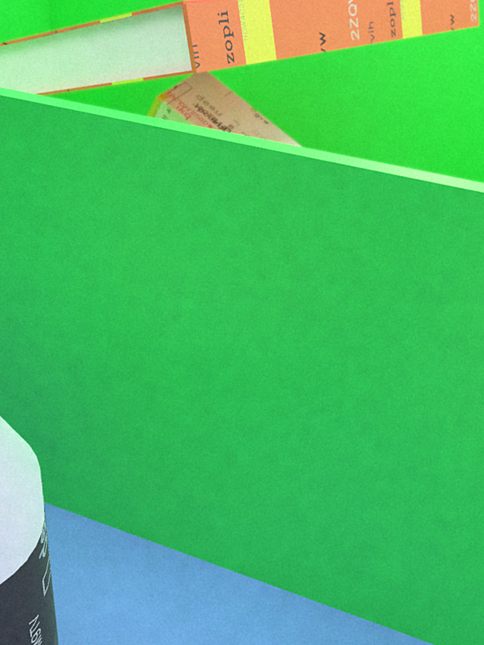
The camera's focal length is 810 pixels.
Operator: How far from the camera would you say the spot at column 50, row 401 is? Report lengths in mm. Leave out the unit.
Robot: 301
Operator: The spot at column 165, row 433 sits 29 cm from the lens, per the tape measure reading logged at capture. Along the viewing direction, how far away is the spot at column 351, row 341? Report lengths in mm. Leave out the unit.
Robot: 241
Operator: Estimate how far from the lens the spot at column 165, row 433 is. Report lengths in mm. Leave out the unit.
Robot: 290
